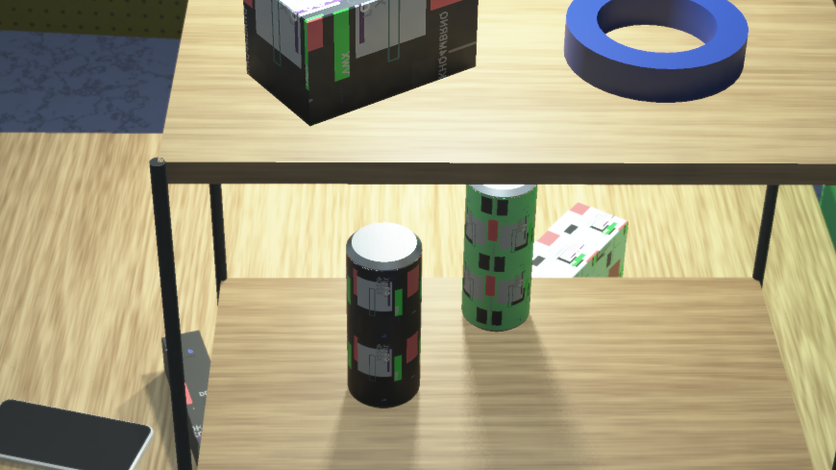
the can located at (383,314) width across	0.051 meters
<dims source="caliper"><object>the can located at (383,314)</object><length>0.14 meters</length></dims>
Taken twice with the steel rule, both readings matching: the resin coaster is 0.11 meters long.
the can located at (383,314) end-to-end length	0.14 meters
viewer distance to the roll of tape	1.038 meters
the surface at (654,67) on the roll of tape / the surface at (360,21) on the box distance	0.181 meters
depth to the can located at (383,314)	1.195 meters
